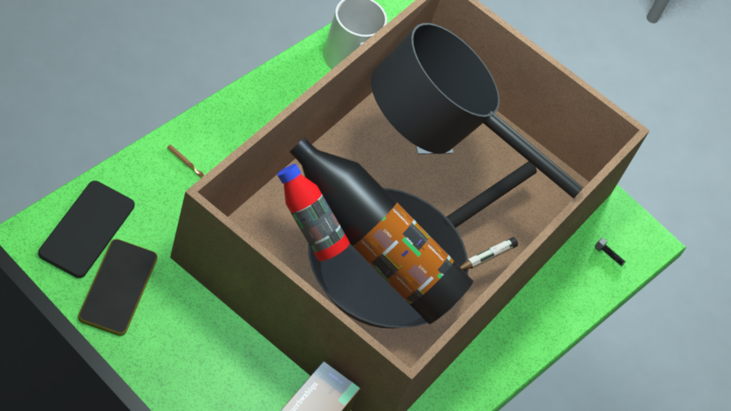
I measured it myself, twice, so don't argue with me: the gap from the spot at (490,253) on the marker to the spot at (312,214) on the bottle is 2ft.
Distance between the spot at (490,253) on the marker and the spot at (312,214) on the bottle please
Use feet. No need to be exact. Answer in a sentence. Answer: The spot at (490,253) on the marker and the spot at (312,214) on the bottle are 2ft apart.
